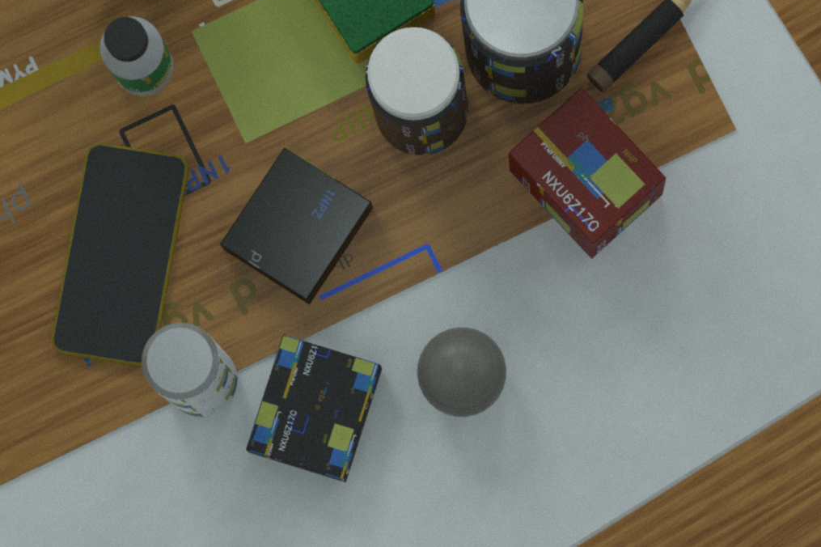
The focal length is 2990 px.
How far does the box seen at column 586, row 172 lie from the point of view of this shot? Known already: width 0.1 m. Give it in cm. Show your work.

Physical size = 10.0 cm (from the question)
Edges: (541, 124), (632, 222)
Apparent size = sqrt((632 - 541)^2 + (222 - 124)^2) = 134 px
Distance = focal length * physical size / apparent size = 2990 * 10.0 / 134 = 223.1 cm
